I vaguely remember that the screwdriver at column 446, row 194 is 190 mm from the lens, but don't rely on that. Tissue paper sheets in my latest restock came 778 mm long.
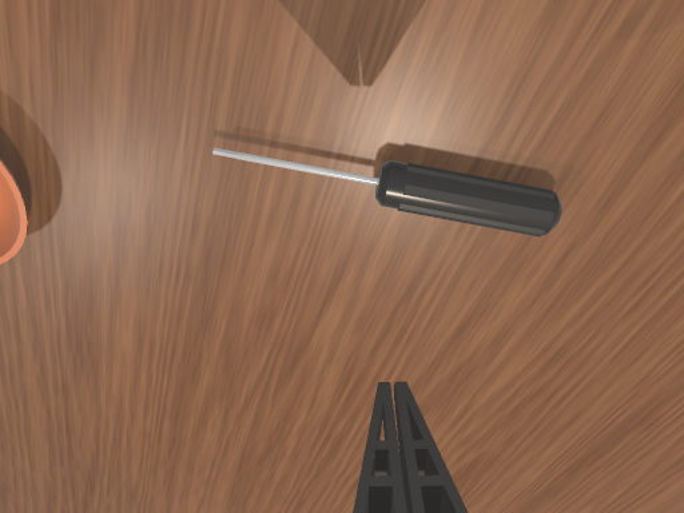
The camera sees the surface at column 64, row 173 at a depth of 215 mm.
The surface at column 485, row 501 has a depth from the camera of 356 mm.
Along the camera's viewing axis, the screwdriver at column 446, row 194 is 187 mm out.
